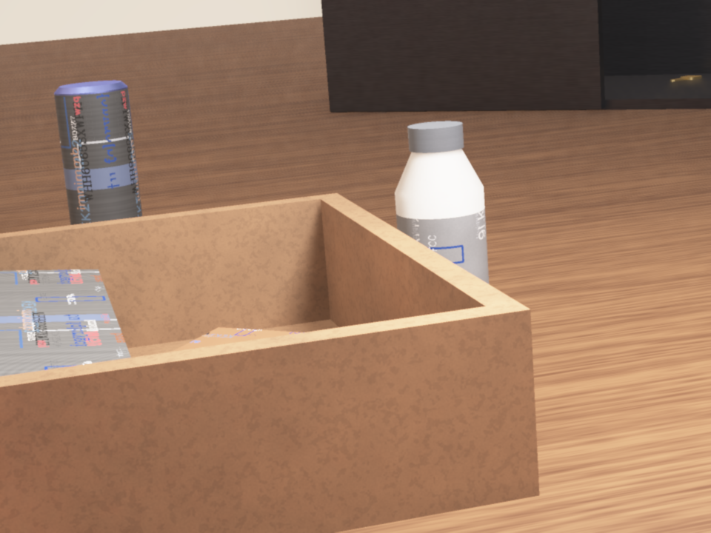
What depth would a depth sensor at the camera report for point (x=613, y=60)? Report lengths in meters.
1.955 m
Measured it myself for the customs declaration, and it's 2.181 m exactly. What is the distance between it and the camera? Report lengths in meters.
2.181 m
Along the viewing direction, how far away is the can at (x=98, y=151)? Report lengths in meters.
1.072 m
